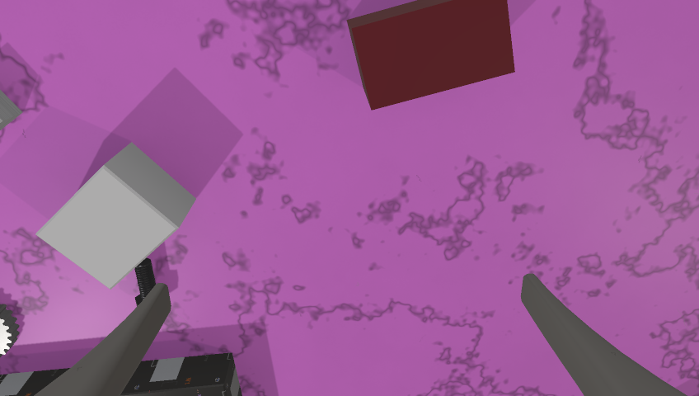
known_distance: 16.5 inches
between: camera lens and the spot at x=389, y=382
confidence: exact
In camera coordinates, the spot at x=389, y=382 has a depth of 16.5 inches.
